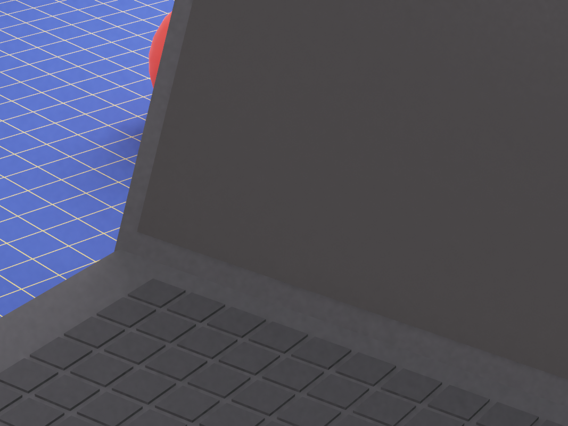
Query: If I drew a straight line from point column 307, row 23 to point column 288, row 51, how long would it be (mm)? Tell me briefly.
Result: Roughly 14 mm in a straight line.
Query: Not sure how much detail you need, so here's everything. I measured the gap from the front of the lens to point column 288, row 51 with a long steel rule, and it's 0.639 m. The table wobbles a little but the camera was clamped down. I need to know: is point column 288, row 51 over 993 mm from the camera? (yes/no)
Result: no
